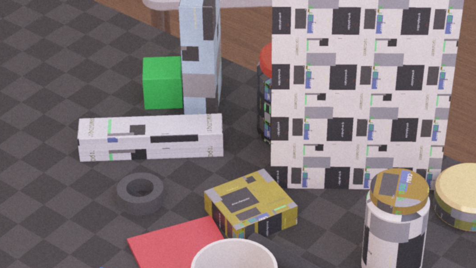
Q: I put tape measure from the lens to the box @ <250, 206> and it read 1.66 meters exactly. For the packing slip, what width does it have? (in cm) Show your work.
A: Distance from the camera = 166.0 cm (given)
Edge pixels: (215, 221), (286, 194)
Apparent size = √((286 - 215)² + (221 - 194)²) = 76 px
Focal length ≈ 1170 px
Real size = distance from the camera × apparent size / focal length = 166.0 × 76 / 1170 = 10.8 cm
